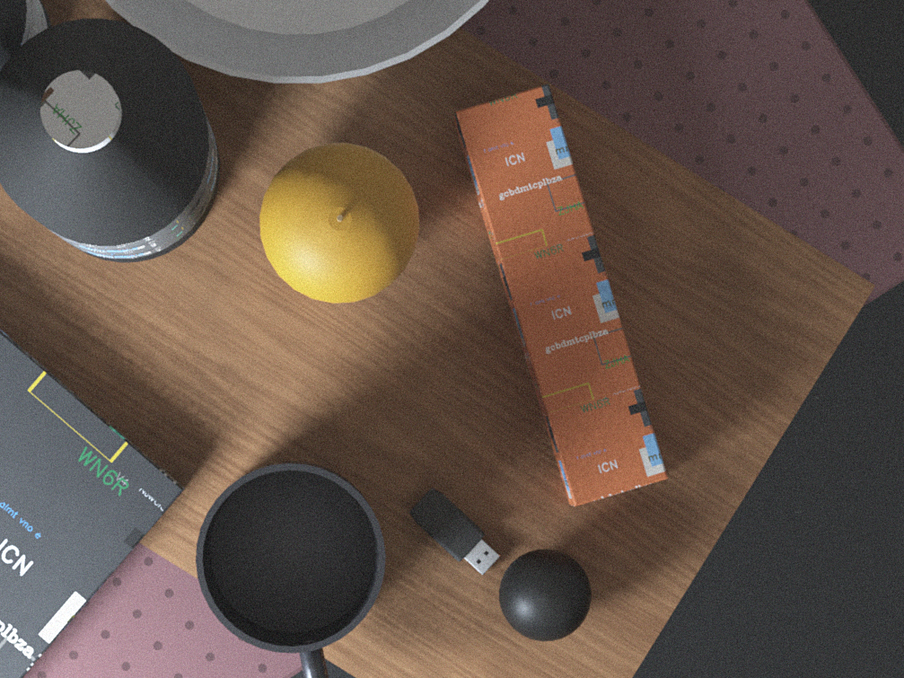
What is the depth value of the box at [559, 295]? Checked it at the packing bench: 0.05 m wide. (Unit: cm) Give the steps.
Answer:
True size = 5.0 cm (as stated)
Edges: (510, 310), (608, 281)
Size in the image = √((608 - 510)² + (310 - 281)²) = 102 px
Focal length ≈ 3500 px
Distance = focal length × true size / size in the image = 3500 × 5.0 / 102 = 171.6 cm
